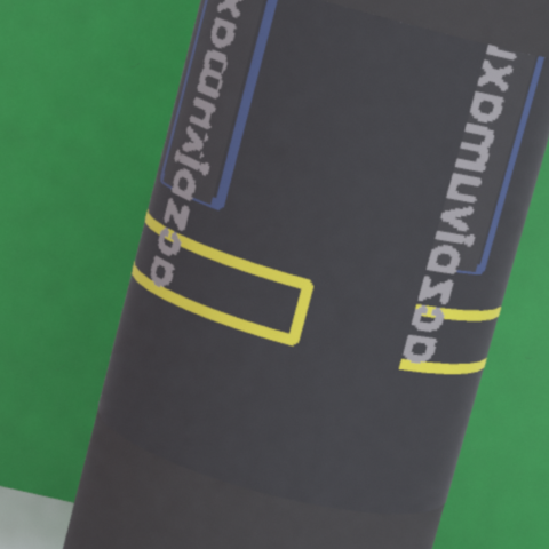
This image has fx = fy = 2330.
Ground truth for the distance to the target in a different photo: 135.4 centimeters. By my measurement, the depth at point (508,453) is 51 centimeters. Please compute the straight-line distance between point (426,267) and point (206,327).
3.7 centimeters
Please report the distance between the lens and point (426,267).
38 centimeters
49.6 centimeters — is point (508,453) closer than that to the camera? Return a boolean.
false
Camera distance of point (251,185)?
37.9 centimeters
